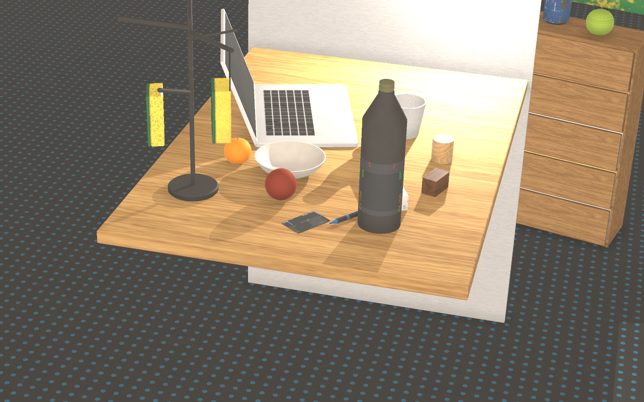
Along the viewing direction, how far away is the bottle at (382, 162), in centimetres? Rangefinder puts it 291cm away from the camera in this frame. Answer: 291
